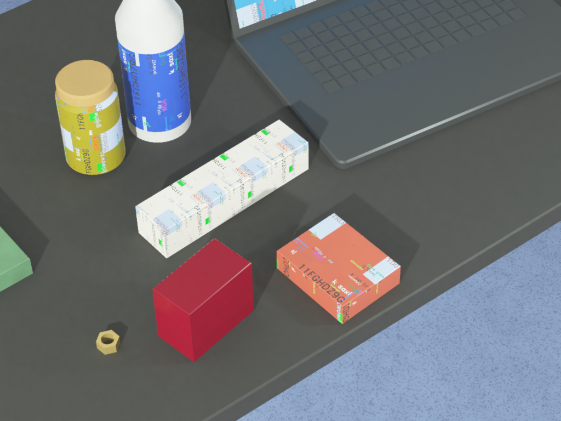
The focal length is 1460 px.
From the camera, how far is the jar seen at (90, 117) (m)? 1.46 meters
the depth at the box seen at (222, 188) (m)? 1.45 meters
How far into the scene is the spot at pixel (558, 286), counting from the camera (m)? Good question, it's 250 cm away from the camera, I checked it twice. 2.5 meters
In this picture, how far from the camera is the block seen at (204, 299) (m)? 1.27 meters
